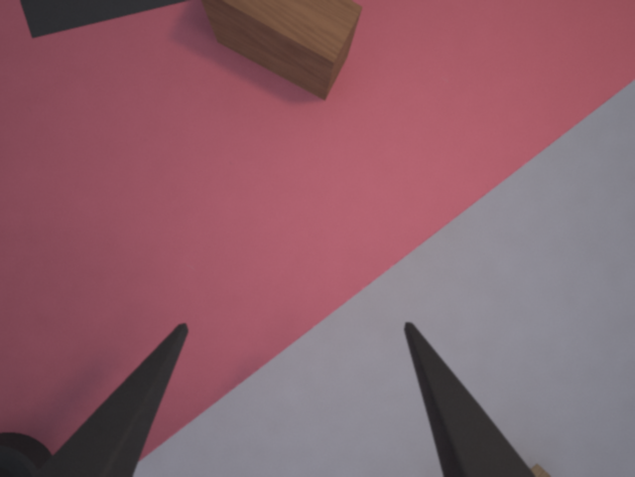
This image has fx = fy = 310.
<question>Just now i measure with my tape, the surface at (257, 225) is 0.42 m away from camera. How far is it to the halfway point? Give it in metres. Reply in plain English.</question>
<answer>Going by the figure you gave, it's 0.21 m.</answer>
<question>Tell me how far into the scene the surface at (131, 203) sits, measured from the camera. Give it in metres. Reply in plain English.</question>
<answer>The scene depth at the surface at (131, 203) is 0.407 m.</answer>
